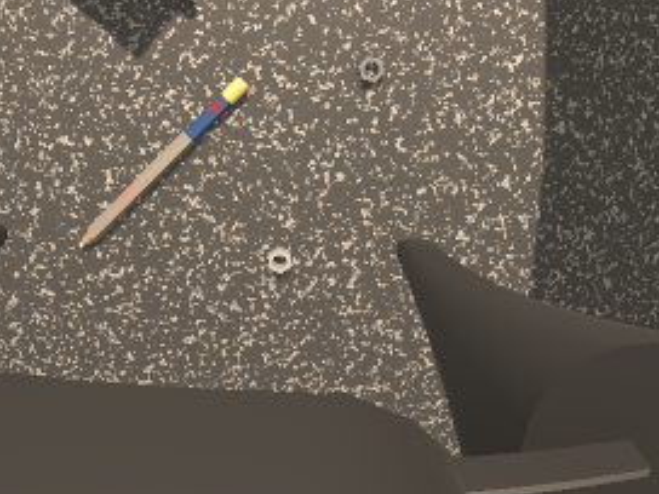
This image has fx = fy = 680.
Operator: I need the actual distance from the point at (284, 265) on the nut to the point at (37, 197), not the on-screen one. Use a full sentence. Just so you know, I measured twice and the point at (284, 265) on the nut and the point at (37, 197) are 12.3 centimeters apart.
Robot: The 3D distance between the point at (284, 265) on the nut and the point at (37, 197) comes to 12.3 centimeters.
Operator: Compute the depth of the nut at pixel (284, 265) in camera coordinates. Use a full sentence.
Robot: The camera sees the nut at pixel (284, 265) at a depth of 31.9 centimeters.
